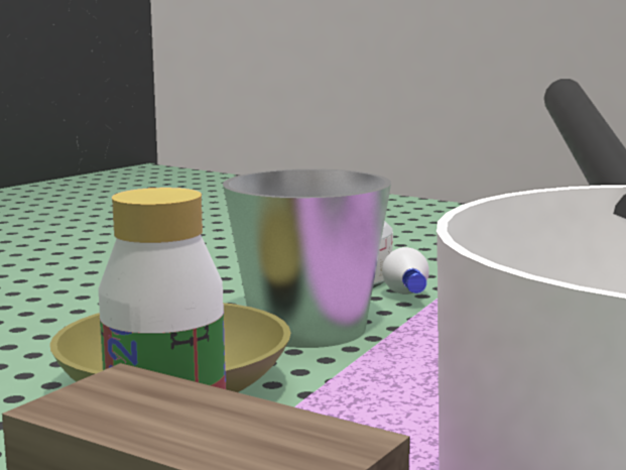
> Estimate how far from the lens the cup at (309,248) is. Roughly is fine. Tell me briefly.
Around 48 cm.
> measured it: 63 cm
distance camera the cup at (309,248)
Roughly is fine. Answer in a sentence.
It's 63 cm away.
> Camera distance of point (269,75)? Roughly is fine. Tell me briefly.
516 cm from the camera.
